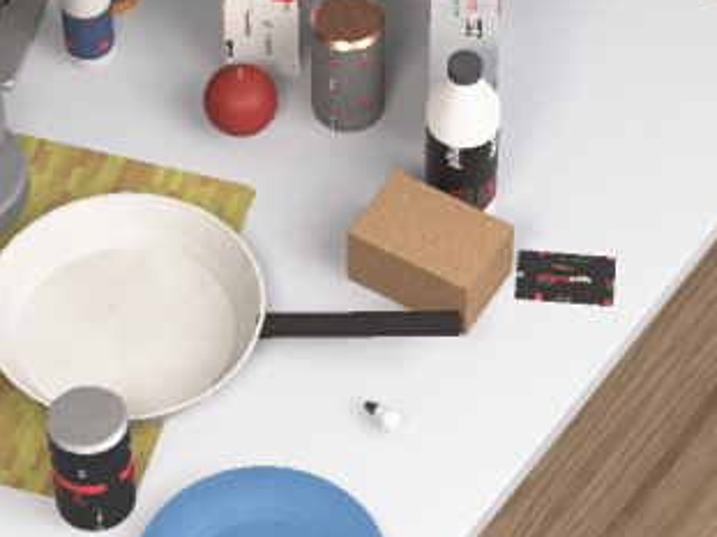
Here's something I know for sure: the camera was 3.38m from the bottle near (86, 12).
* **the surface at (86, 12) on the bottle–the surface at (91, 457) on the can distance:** 0.57m
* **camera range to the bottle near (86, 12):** 3.38m
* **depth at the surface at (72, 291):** 3.27m
